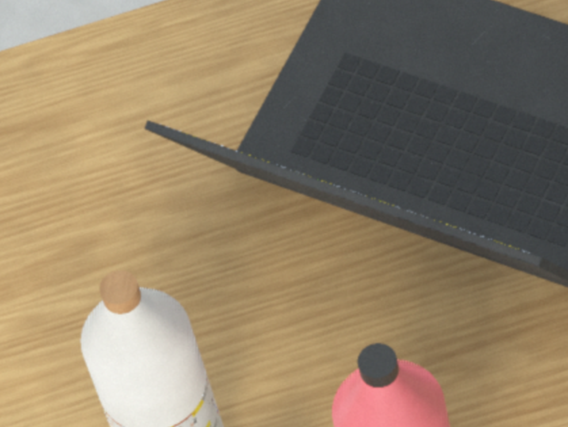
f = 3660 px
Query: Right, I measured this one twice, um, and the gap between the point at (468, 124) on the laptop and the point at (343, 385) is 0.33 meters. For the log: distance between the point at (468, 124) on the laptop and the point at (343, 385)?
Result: 0.33 meters
